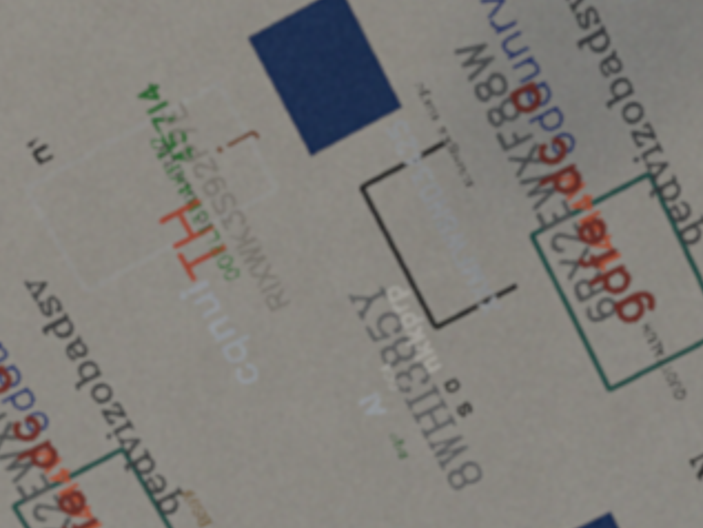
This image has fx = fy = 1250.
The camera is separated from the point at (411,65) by 12 cm.
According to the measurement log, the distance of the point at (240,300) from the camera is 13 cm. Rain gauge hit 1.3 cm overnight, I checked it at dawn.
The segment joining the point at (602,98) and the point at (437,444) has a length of 4 cm.
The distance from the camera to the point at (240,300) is 13 cm.
